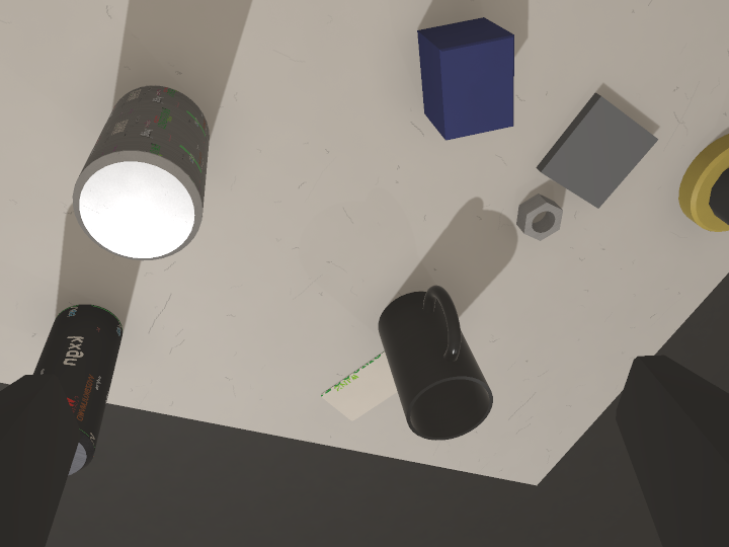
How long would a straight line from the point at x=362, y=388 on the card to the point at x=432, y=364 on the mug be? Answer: Close to 14.8cm.
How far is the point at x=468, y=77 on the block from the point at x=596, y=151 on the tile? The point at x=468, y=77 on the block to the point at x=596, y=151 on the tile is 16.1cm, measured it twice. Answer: The answer is 16.1cm.
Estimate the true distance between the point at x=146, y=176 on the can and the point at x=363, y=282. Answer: I get 24.8cm.
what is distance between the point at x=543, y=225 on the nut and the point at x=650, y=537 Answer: It comes to 244.7cm.
